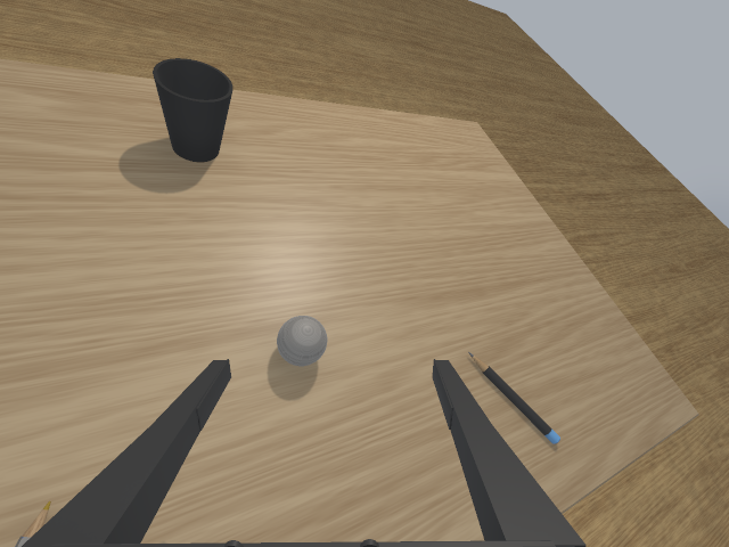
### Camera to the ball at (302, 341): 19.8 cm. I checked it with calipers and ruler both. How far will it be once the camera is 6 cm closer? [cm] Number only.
13.8

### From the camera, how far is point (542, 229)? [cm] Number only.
41.1

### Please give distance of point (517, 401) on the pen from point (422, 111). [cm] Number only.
183.7

